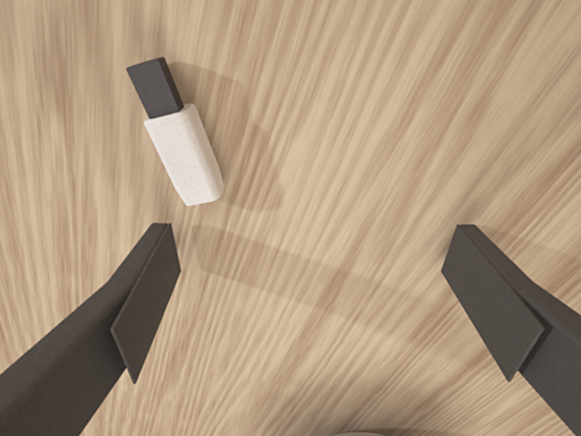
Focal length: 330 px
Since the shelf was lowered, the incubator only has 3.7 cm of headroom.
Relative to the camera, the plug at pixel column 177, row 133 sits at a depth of 8.1 cm.
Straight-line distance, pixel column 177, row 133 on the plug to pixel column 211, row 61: 2 cm.
